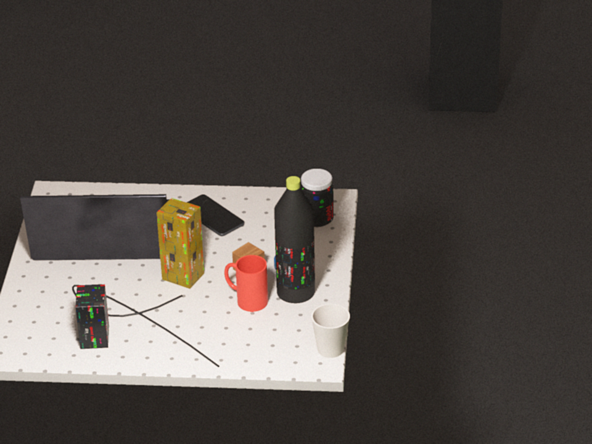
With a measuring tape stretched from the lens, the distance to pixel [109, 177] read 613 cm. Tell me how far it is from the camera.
613 cm

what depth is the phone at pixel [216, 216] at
449 cm

